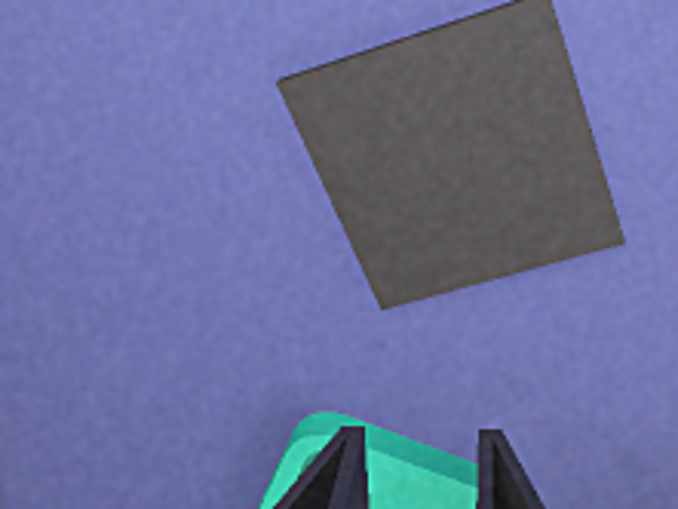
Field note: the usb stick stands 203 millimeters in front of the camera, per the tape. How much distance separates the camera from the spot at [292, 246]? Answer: 304 millimeters
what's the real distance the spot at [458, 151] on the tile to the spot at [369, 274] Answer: 56 millimeters
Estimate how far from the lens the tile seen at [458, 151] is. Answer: 270 millimeters
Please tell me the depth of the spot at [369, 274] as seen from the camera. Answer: 299 millimeters
